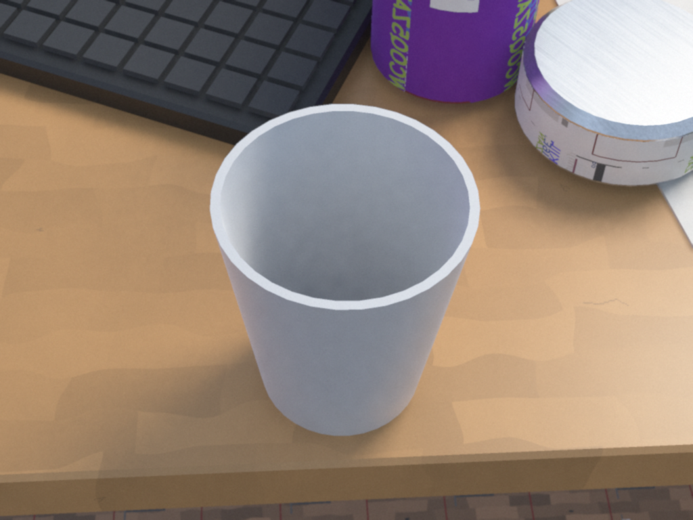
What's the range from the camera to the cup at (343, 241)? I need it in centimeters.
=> 43 cm
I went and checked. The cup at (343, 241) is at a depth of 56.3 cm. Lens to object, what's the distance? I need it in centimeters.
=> 56.3 cm
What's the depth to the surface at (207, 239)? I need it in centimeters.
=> 62.1 cm
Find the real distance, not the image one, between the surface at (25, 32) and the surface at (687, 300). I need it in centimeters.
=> 38.5 cm
